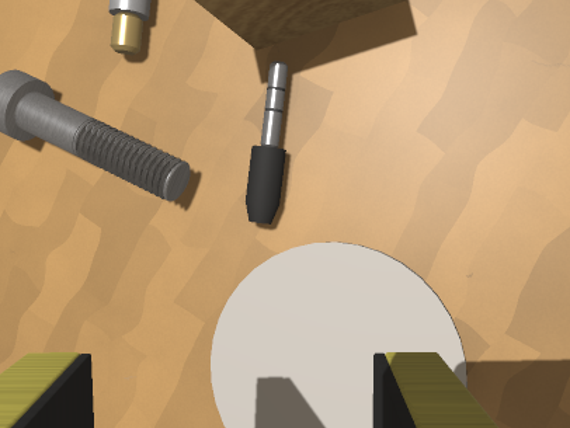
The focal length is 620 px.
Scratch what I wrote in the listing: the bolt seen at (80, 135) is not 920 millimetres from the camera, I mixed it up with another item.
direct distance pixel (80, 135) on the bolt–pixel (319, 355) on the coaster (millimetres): 115
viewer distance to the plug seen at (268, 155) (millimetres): 211
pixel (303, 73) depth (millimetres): 220
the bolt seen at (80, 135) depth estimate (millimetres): 224
